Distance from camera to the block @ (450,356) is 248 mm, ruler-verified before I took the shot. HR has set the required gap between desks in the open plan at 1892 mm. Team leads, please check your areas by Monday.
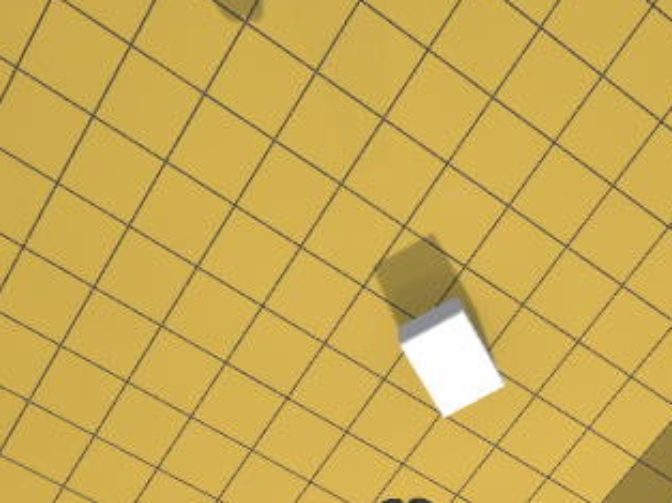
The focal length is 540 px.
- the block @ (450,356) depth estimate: 248 mm.
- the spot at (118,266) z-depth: 277 mm.
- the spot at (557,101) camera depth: 241 mm.
